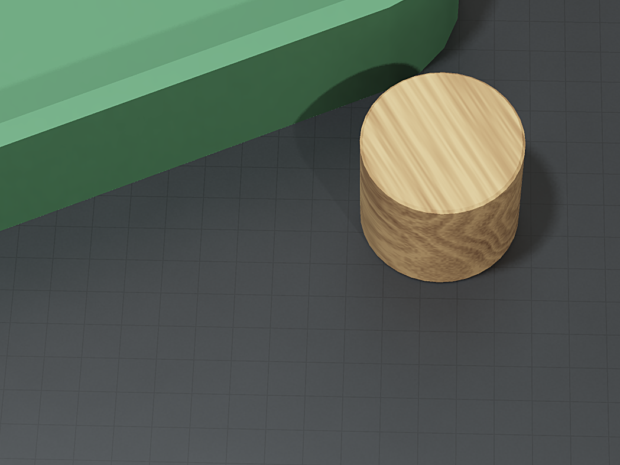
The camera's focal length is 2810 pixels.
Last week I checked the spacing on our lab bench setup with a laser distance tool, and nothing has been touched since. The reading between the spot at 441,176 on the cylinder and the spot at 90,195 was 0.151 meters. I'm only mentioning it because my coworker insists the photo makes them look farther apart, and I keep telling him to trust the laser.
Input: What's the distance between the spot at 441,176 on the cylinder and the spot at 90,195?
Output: 0.151 meters
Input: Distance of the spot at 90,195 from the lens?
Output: 1.127 meters
